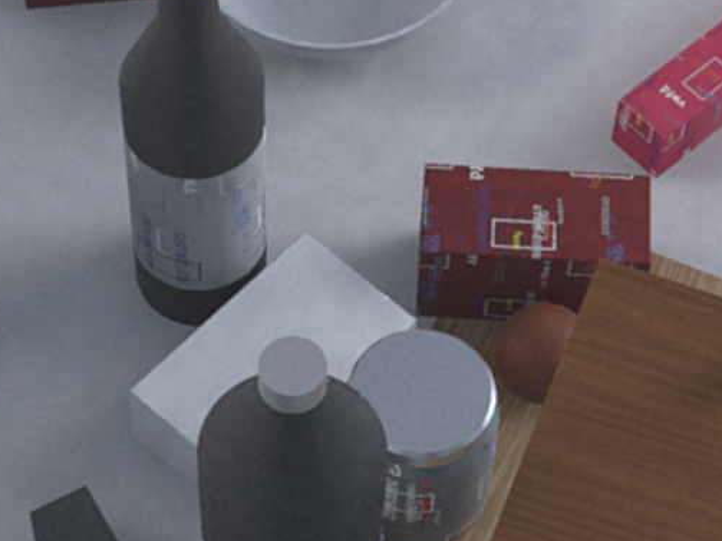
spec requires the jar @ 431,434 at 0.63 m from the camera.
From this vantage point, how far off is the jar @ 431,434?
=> 1.37 m
